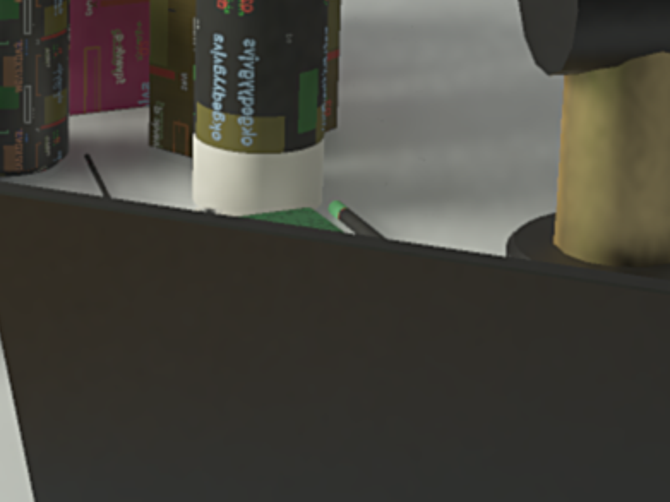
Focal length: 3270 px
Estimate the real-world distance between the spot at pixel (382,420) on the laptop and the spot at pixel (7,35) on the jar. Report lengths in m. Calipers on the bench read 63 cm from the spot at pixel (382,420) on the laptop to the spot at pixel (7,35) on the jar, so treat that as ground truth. 0.63
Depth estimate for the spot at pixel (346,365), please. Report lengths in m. 1.33
